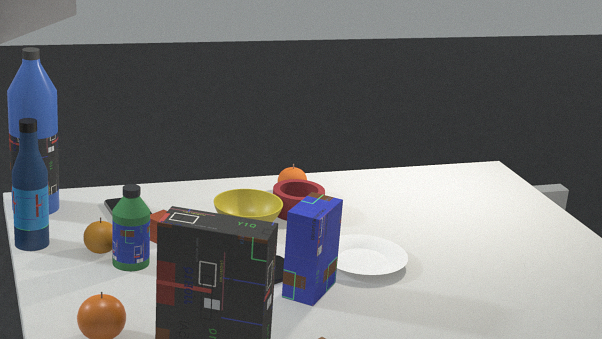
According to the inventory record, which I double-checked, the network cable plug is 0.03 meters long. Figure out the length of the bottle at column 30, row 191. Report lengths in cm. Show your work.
Depth ≈ 172.1 cm
Opposite edges: (27, 117), (32, 251)
Size in the image = √((32 − 27)² + (251 − 117)²) = 134 px
Focal length ≈ 1000 px
Actual size = depth × size in the image ÷ focal length = 172.1 × 134 ÷ 1000 = 23.1 cm
